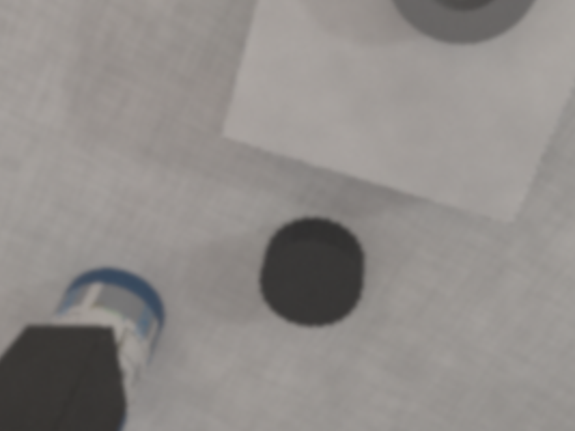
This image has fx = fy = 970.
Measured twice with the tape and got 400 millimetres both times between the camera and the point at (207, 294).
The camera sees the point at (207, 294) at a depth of 400 millimetres.
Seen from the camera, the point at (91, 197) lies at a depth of 384 millimetres.
